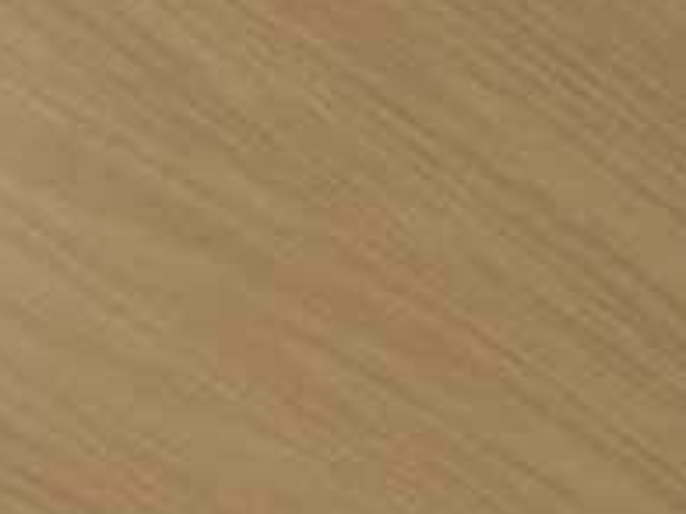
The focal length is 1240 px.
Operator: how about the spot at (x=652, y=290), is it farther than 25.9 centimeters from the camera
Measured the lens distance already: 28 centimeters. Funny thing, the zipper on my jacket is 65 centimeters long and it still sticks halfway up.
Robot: yep
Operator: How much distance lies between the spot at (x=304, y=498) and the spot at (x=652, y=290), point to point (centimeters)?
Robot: about 8.9 centimeters
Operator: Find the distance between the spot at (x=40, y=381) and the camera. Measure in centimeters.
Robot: about 26.9 centimeters
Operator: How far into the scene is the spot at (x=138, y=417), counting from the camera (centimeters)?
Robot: about 27 centimeters
